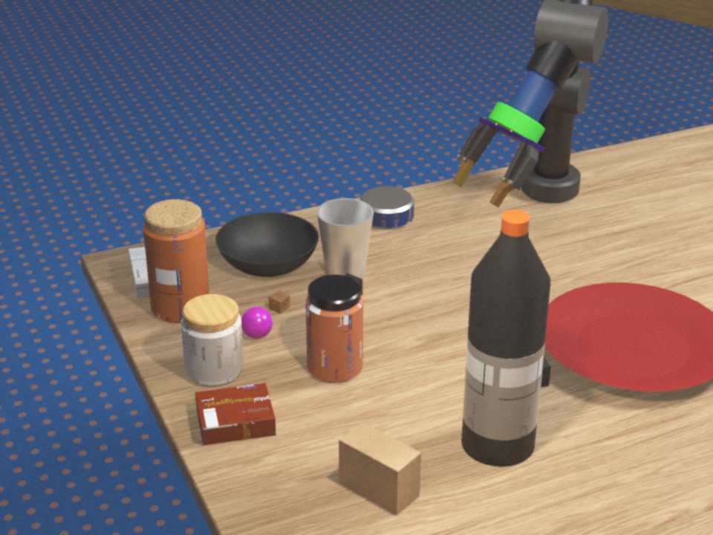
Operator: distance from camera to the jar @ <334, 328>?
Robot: 1.58 m
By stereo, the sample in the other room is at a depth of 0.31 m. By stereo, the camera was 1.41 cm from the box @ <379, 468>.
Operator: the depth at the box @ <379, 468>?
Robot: Roughly 1.41 m. The 1.41 cm figure must have the wrong number or unit.
